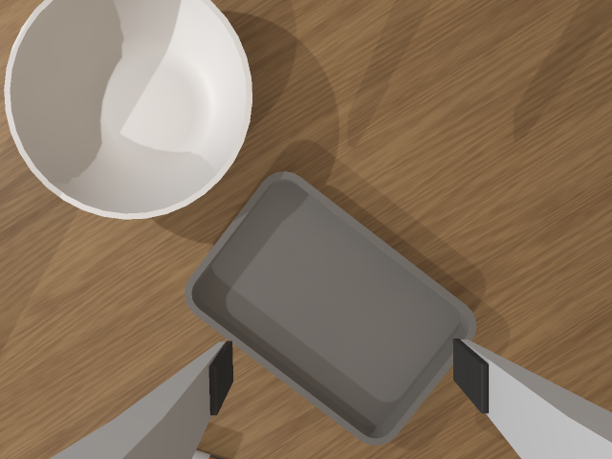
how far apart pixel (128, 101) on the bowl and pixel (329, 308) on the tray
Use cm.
16.5cm.
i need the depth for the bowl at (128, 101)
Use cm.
21.4cm.
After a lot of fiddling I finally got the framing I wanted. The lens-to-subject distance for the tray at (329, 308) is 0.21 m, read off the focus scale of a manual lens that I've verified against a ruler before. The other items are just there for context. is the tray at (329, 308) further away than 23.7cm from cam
No.
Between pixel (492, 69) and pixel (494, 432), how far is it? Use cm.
20.5cm.
